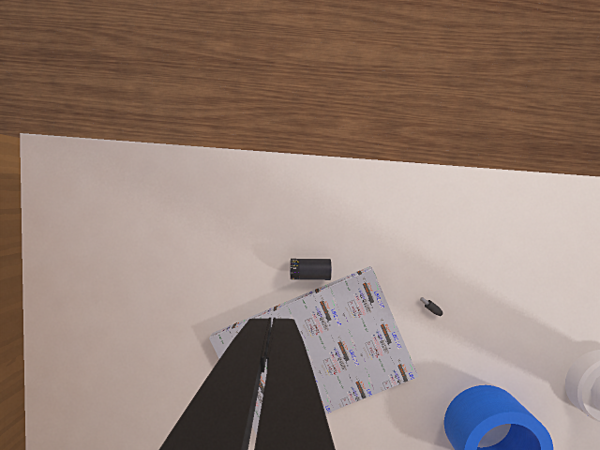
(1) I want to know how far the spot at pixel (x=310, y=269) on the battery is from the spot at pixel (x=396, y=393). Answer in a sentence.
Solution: The distance from the spot at pixel (x=310, y=269) on the battery to the spot at pixel (x=396, y=393) is 212 millimetres.
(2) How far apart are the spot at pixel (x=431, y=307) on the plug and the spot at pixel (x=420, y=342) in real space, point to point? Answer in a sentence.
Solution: As the crow flies, the spot at pixel (x=431, y=307) on the plug to the spot at pixel (x=420, y=342) is 54 millimetres.
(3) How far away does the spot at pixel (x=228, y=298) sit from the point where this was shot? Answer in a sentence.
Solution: The spot at pixel (x=228, y=298) has a depth from the camera of 371 millimetres.
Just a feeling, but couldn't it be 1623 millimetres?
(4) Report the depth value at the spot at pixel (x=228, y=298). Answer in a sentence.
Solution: The spot at pixel (x=228, y=298) sits 371 millimetres from the camera.
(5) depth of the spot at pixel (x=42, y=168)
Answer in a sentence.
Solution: Relative to the camera, the spot at pixel (x=42, y=168) sits at a depth of 358 millimetres.
